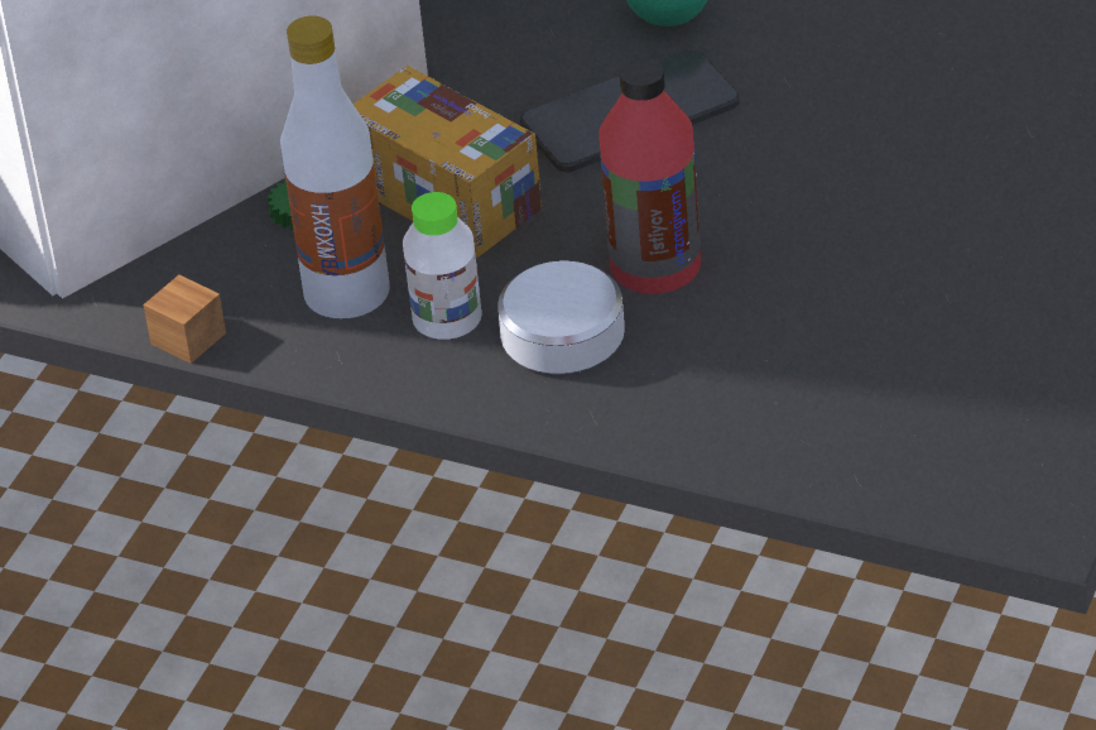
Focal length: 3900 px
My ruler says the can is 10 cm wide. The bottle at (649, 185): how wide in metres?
0.07 m
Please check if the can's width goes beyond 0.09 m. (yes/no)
yes
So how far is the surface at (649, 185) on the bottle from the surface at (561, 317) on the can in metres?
0.13 m
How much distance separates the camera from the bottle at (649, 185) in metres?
3.16 m
